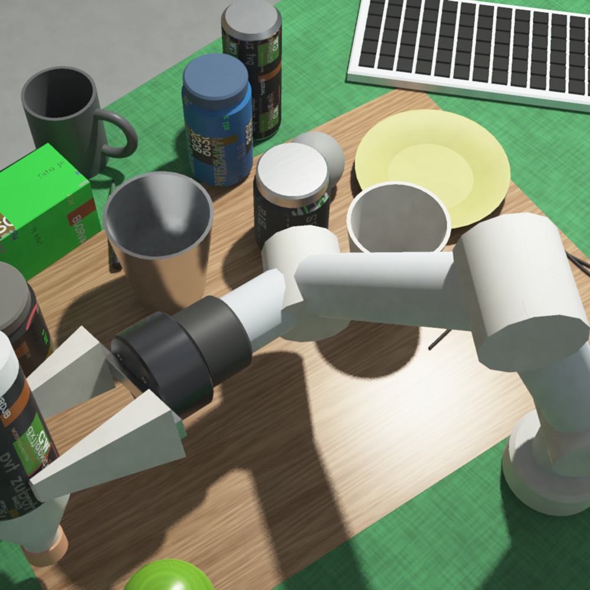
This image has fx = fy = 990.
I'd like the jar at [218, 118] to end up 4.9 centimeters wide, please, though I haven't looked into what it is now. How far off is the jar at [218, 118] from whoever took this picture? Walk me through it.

Actual size ≈ 5.9 cm
Opposite edges: (184, 121), (251, 118)
Size in pixels = sqrt((251 - 184)^2 + (121 - 118)^2) = 67 px
Depth = focal length * actual size / size in pixels = 990 * 5.9 / 67 = 87.2 cm
